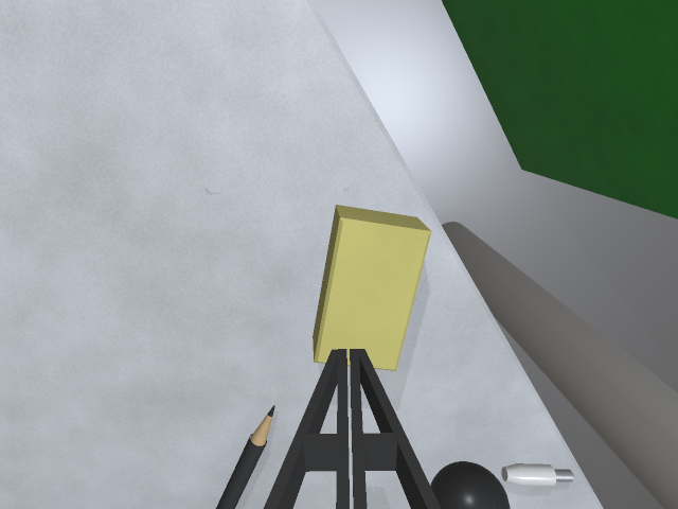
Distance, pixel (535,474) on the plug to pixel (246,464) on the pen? 13.5 cm
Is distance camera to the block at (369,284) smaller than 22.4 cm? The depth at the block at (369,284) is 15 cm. yes
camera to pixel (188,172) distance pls 15.3 cm
